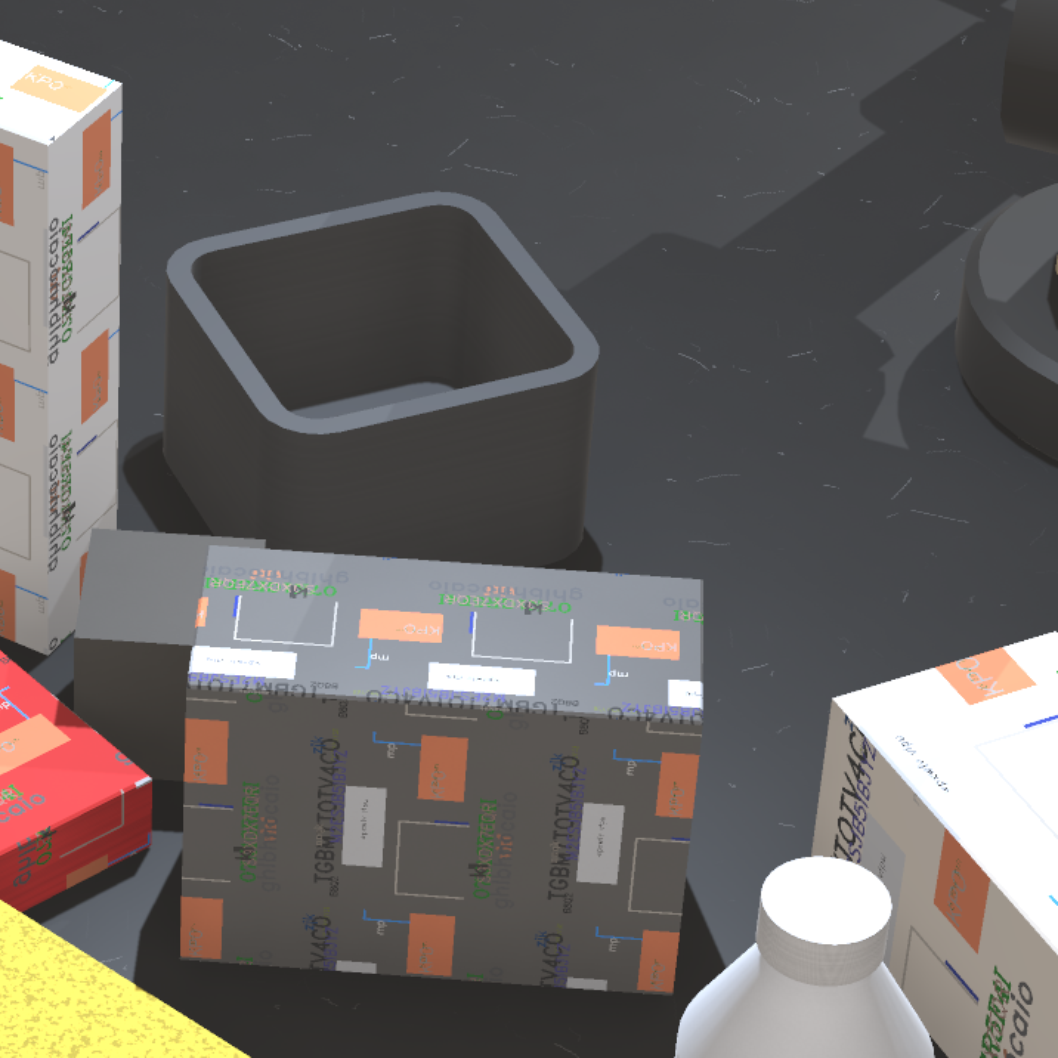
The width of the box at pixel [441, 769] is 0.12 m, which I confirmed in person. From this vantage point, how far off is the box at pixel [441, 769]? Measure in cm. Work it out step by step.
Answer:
Real span = 12.0 cm (from the question)
Edge pixels: (185, 751), (695, 788)
Apparent span = sqrt((695 - 185)^2 + (788 - 751)^2) = 511 px
Focal length ≈ 4690 px
Distance = focal length * real span / apparent span = 4690 * 12.0 / 511 = 110.1 cm
